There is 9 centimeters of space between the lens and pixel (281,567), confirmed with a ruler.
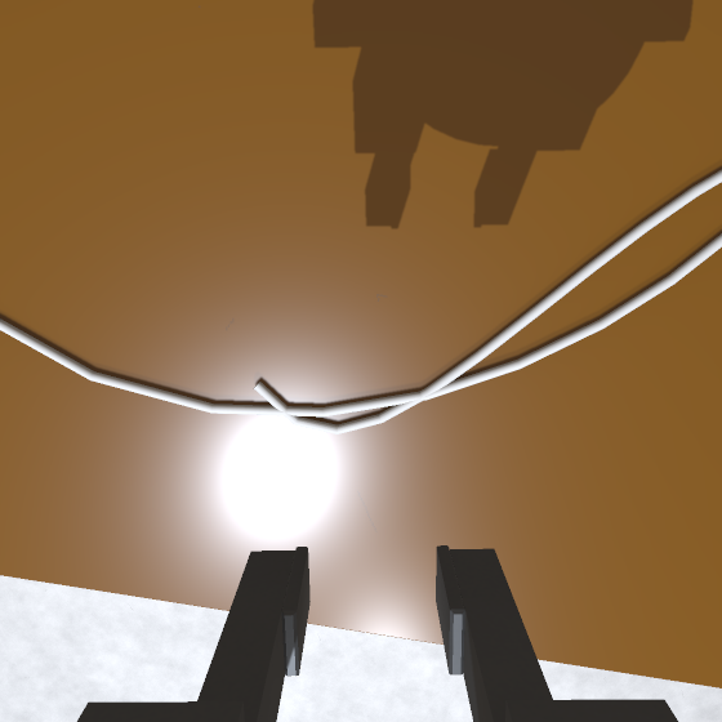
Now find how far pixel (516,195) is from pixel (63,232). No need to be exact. Straight line: 13 centimeters.
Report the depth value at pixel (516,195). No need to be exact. It's 17 centimeters away.
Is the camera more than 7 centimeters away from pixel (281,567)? yes
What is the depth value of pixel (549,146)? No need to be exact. The camera is 16 centimeters from pixel (549,146).
